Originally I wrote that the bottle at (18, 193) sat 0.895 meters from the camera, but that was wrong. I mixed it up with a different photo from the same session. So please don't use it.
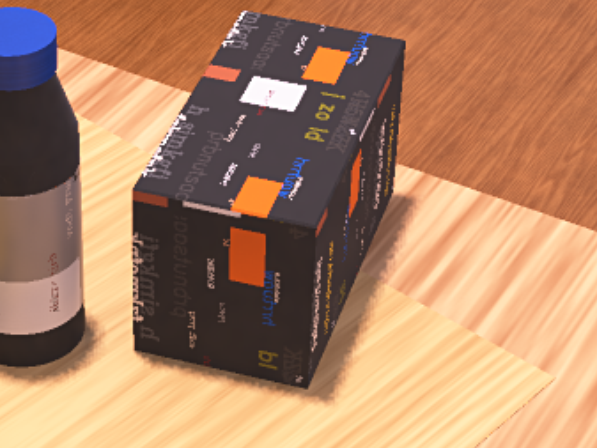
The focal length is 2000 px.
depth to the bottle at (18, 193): 0.652 meters
